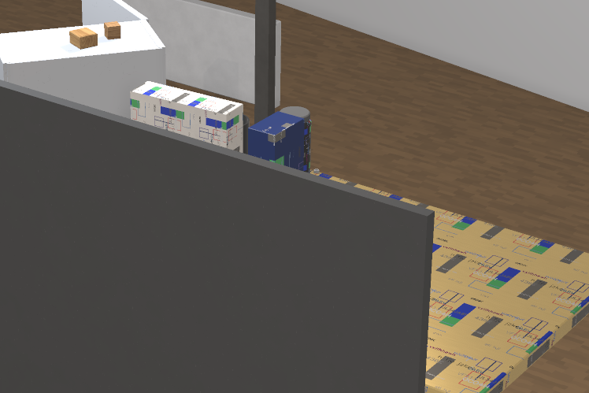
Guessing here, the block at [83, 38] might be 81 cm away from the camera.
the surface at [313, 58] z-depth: 659 cm
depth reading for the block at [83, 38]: 325 cm
